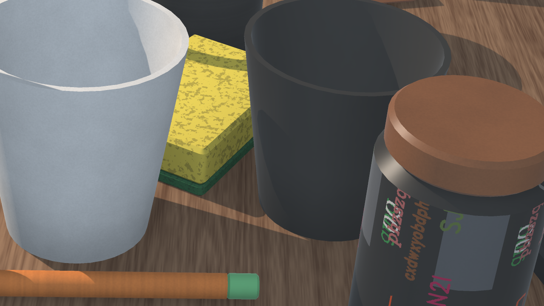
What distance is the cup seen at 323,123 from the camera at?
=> 517 mm or so.
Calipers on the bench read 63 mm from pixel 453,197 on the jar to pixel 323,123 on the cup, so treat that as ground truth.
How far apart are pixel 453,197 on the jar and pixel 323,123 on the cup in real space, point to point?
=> 63 mm, as you mentioned.
